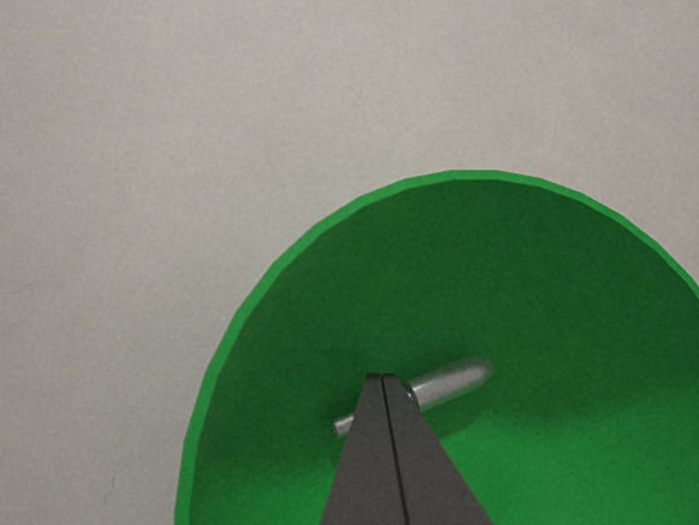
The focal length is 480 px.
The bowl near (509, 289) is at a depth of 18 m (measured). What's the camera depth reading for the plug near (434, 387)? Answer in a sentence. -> The camera is 16.7cm from the plug near (434, 387).
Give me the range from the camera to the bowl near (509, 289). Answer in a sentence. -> I think there's been a mix-up: it looks like 18cm, not 18 m.
